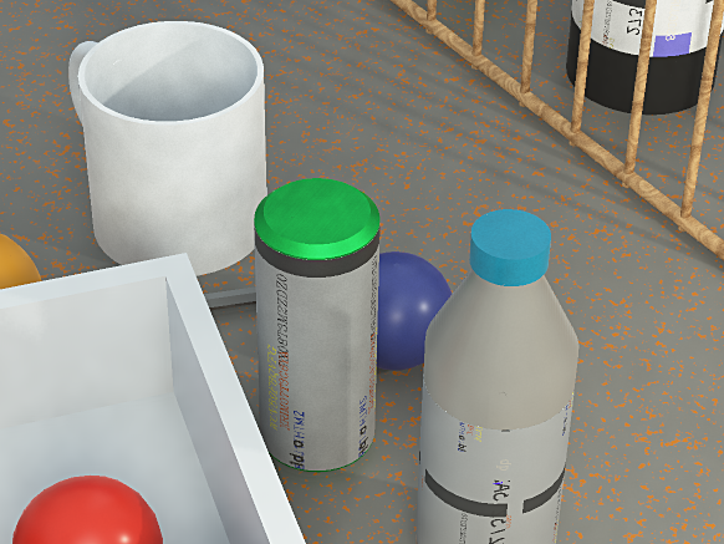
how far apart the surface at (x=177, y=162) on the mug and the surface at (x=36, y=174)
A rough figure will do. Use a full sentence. Taking depth into account, the surface at (x=177, y=162) on the mug and the surface at (x=36, y=174) are 0.14 m apart.
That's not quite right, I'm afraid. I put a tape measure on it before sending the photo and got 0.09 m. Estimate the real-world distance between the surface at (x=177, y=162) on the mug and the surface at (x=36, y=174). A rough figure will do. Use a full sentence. The surface at (x=177, y=162) on the mug and the surface at (x=36, y=174) are 0.09 m apart.
